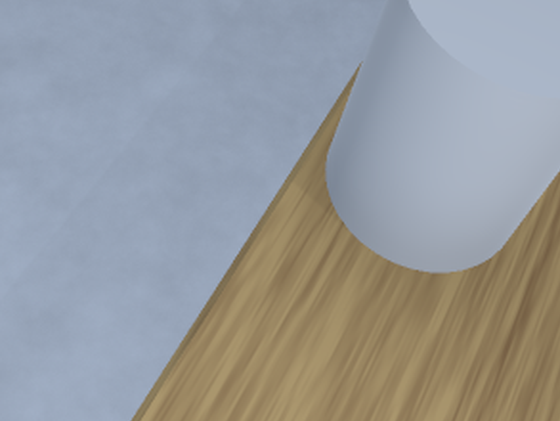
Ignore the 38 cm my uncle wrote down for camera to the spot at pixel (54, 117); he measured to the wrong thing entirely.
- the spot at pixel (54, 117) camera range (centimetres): 112.4
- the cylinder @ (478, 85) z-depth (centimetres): 17.3
